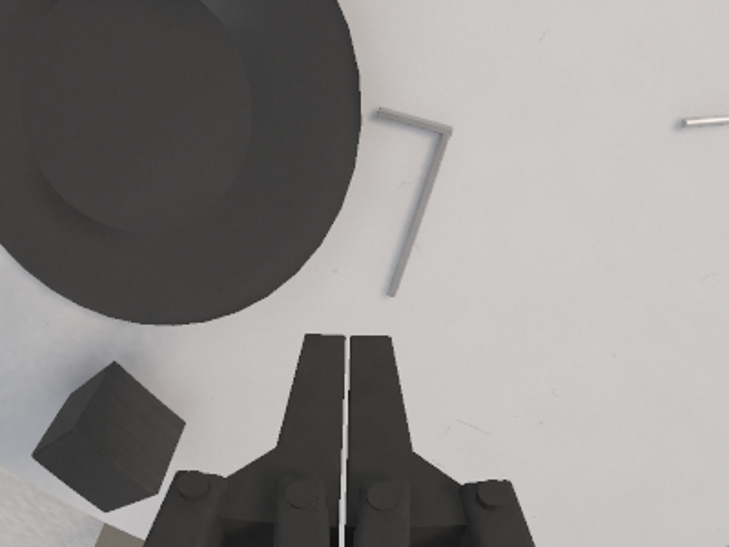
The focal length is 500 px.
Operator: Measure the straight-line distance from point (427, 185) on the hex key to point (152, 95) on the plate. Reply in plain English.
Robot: They're about 11.4 cm apart.
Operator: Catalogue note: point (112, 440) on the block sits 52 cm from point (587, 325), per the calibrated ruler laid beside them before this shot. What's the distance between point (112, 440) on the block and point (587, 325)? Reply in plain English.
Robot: I'll go with the given 52 cm.
